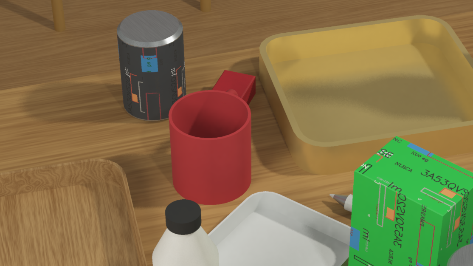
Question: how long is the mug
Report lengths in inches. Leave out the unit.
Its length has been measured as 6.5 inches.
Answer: 6.5

